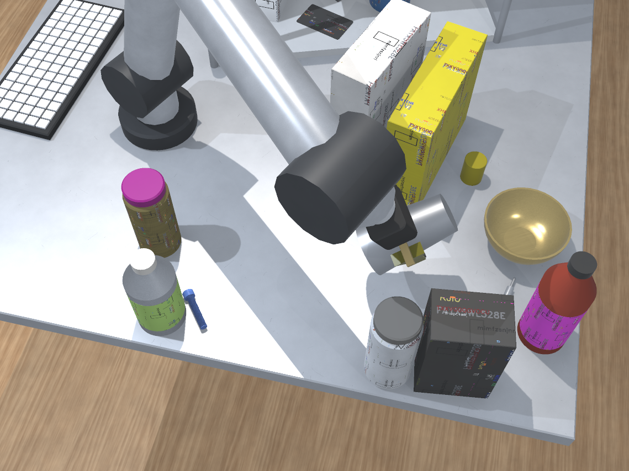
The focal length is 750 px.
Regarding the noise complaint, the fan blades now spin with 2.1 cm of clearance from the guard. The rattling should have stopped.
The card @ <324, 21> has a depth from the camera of 131.4 cm.
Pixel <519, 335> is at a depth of 100.3 cm.
